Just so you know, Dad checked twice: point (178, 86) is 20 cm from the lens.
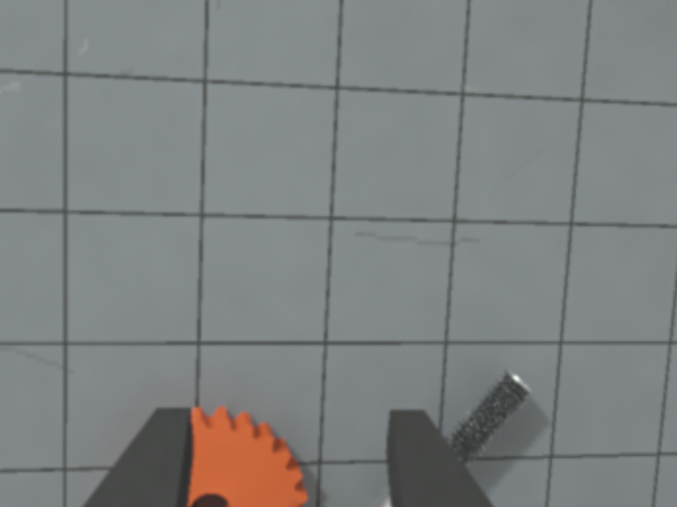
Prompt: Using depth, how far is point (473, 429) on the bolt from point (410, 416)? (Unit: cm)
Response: It comes to 5 cm.

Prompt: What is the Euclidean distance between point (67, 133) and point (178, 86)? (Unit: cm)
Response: 3 cm

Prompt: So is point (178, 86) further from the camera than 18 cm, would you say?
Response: Yes

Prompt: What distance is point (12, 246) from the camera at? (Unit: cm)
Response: The depth is 20 cm.

